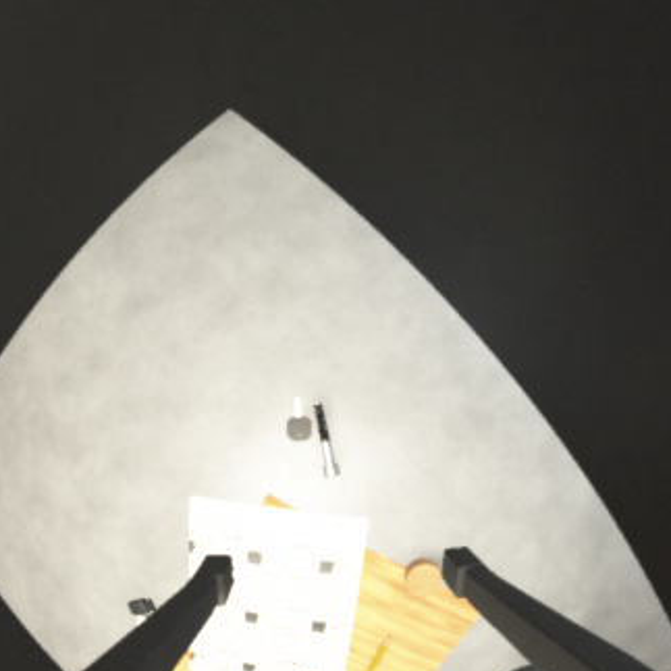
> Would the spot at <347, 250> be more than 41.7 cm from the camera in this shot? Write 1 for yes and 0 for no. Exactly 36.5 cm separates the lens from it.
0
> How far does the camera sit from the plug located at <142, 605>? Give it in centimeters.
31.4 cm.
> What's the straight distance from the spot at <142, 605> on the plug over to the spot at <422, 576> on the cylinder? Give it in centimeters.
27.9 cm.
